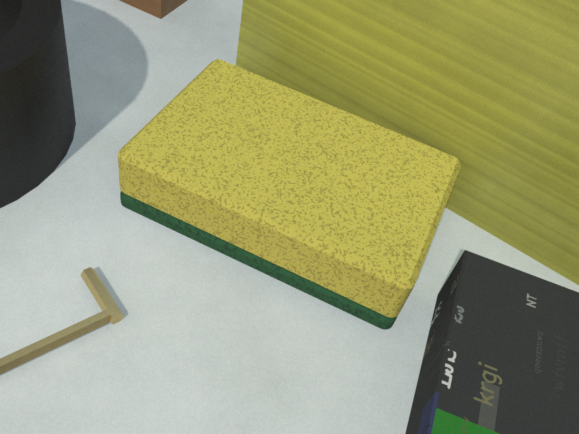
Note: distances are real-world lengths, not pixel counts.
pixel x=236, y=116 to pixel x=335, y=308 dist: 7 cm.
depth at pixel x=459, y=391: 15 cm.
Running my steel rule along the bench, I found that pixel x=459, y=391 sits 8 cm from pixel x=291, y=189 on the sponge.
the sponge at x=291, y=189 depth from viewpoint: 20 cm.
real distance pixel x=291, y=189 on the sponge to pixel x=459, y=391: 8 cm.
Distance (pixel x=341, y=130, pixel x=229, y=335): 8 cm.
